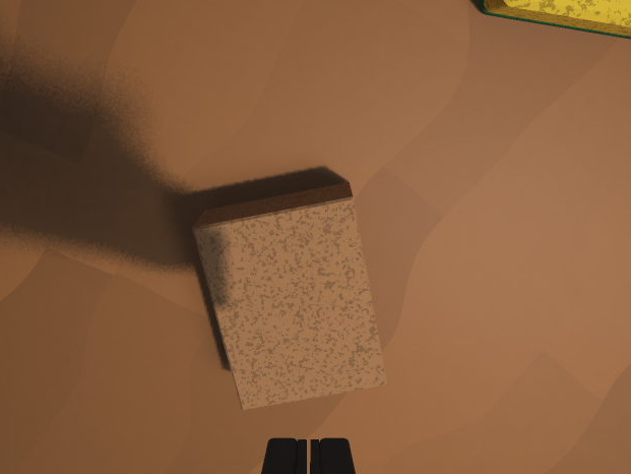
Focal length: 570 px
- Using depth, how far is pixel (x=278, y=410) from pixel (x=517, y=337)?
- About 9.5 cm.
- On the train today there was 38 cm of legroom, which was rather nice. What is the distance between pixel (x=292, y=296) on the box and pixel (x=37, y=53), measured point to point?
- About 11.3 cm.
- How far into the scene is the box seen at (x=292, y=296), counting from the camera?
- About 18.3 cm.
